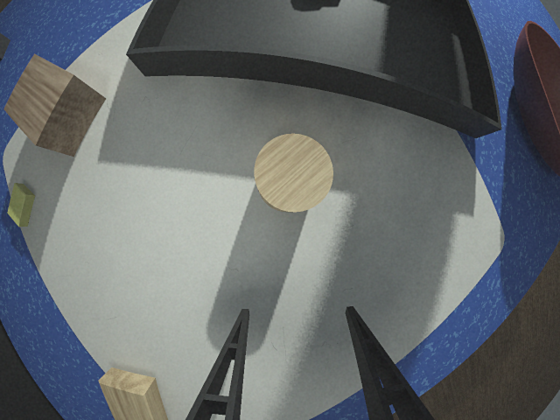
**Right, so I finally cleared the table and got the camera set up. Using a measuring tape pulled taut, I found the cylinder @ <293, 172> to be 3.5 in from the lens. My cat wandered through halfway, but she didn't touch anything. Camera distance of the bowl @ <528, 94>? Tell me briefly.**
The range from the camera to the bowl @ <528, 94> is 4.1 in.

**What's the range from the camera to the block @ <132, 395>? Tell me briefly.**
Seen from the camera, the block @ <132, 395> lies at a depth of 3.9 in.

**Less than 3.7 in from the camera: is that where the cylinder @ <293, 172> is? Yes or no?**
yes

